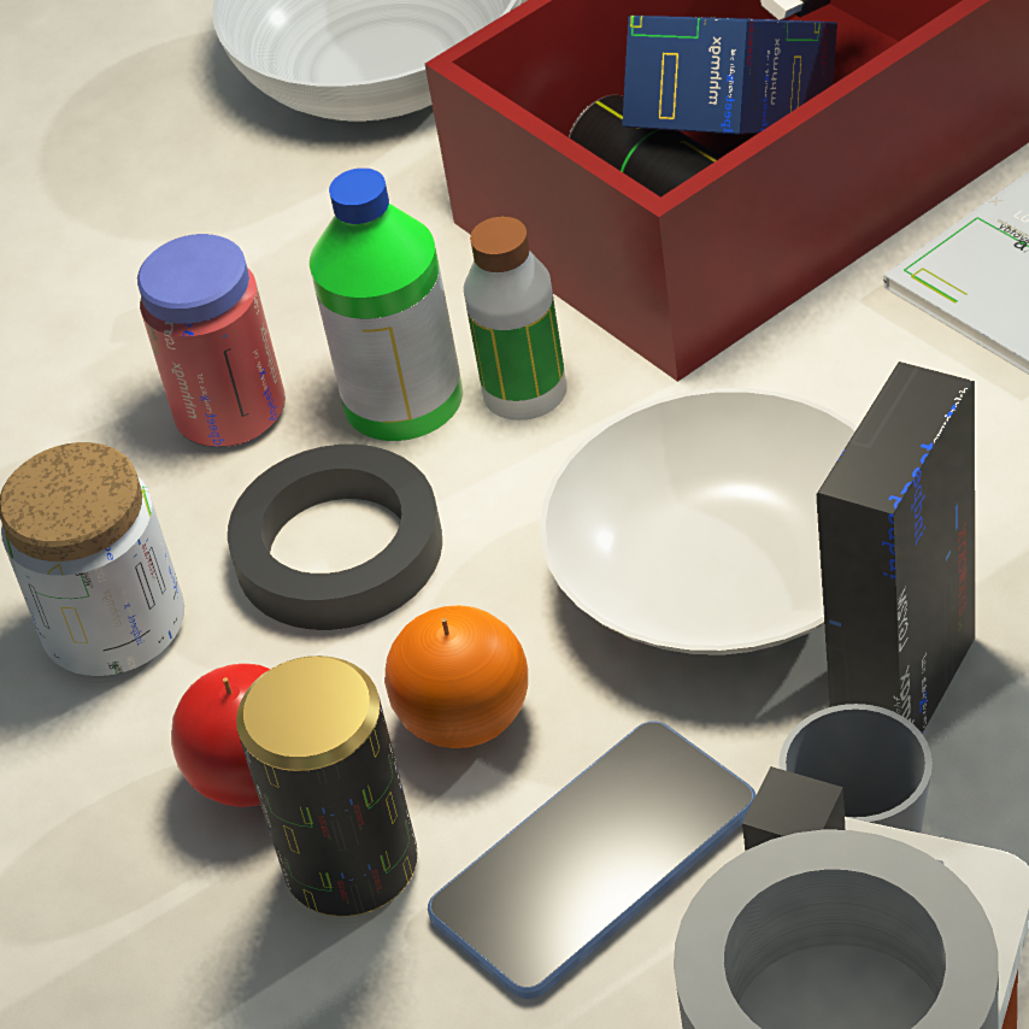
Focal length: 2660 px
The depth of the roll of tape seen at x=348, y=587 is 137.9 centimeters.
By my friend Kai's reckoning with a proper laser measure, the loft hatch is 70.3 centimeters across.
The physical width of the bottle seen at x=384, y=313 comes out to 6.7 centimeters.
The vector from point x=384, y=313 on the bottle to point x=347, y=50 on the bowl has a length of 37.5 centimeters.
